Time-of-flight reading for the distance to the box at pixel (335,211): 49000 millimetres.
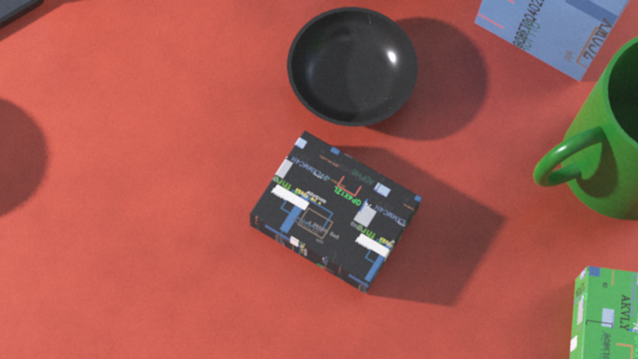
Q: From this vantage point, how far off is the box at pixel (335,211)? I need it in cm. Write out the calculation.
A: 49000 millimetres can't be right, so I'll go by the picture.
Actual size ≈ 9.0 cm
Edge pixels: (274, 175), (394, 246)
Apparent size = √((394 − 274)² + (246 − 175)²) = 139 px
Focal length ≈ 1280 px
Depth = focal length × actual size ÷ apparent size = 1280 × 9.0 ÷ 139 = 82.9 cm
